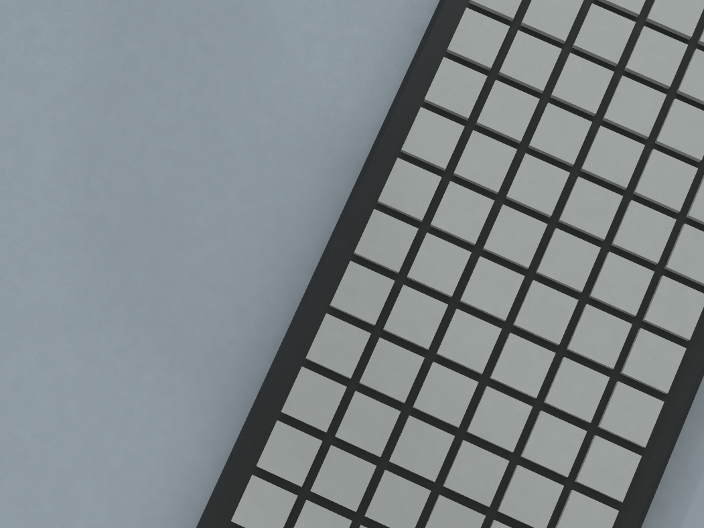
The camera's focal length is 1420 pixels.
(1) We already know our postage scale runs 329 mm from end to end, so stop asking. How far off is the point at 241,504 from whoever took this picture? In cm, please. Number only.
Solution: 44.9
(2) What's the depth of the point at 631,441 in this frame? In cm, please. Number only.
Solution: 45.6
